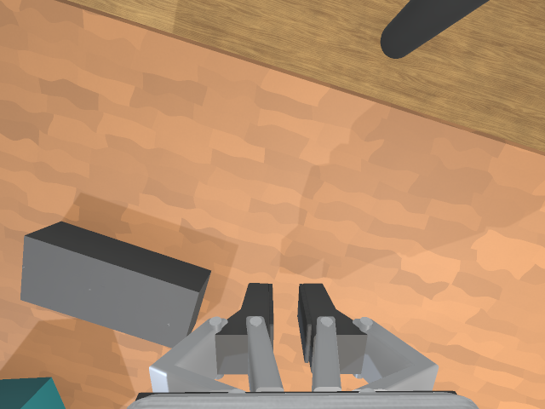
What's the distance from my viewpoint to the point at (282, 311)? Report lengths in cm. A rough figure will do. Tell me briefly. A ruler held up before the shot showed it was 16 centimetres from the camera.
Using the given value, 16 centimetres.
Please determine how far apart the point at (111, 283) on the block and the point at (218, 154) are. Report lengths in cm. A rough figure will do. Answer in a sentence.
I get 9 centimetres.
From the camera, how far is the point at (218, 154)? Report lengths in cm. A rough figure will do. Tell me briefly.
14 centimetres from the camera.
